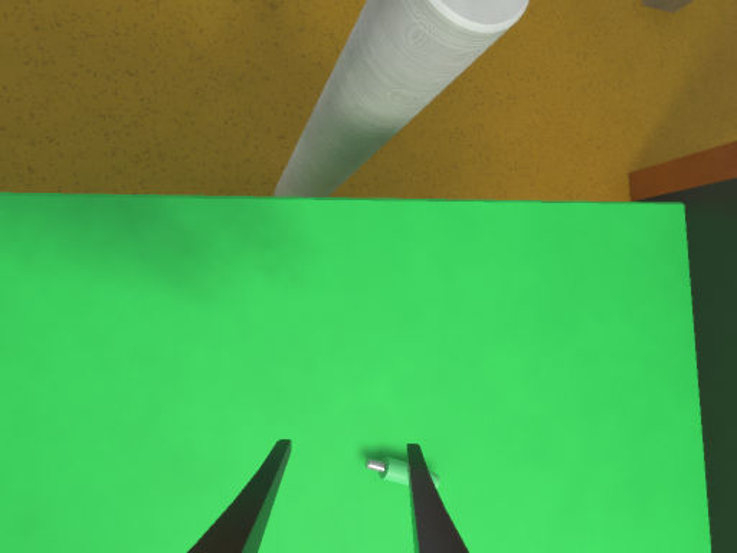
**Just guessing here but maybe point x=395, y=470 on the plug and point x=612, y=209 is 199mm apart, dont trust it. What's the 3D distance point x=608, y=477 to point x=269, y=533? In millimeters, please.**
235mm

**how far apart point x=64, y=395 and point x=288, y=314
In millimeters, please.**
106mm

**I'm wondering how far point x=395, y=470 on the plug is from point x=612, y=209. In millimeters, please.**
241mm

